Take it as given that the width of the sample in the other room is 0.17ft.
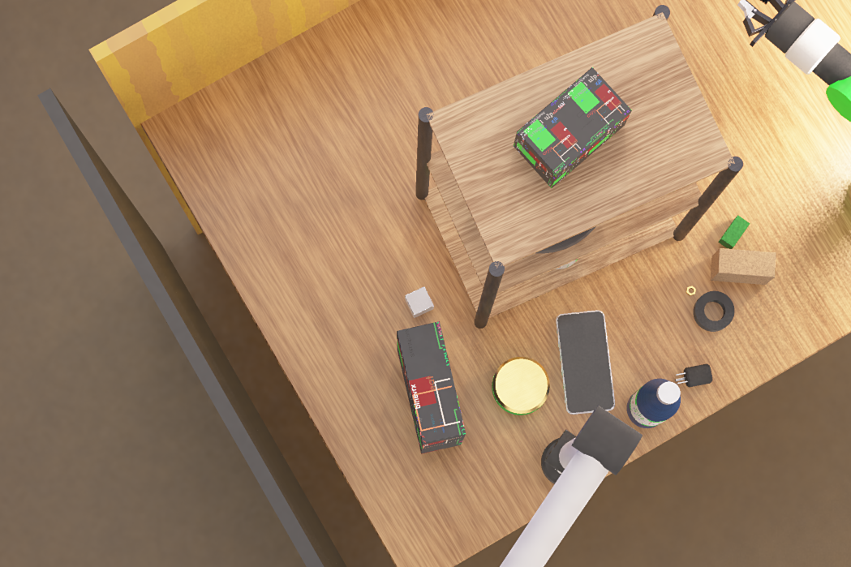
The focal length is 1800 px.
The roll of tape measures 0.2ft across.
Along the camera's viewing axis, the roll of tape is 8.9ft out.
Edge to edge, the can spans 0.3ft.
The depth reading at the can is 8.7ft.
